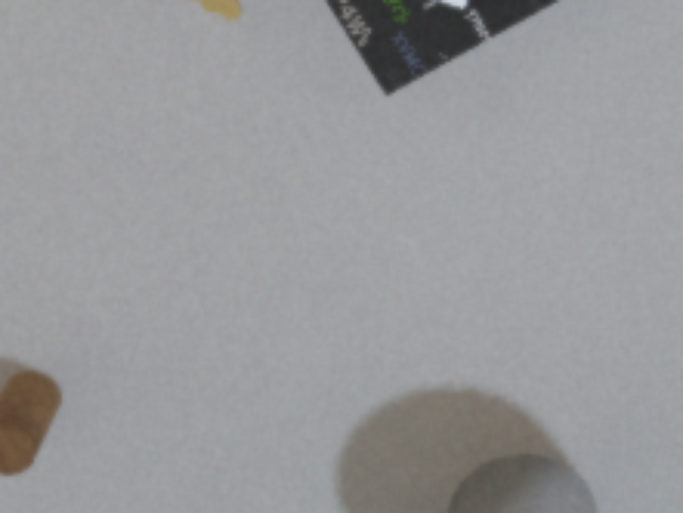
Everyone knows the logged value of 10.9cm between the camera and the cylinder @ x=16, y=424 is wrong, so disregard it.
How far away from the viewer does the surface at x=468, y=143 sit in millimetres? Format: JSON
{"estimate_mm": 358}

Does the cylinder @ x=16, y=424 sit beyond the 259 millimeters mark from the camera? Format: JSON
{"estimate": true}

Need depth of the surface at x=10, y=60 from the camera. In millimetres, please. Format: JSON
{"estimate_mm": 355}

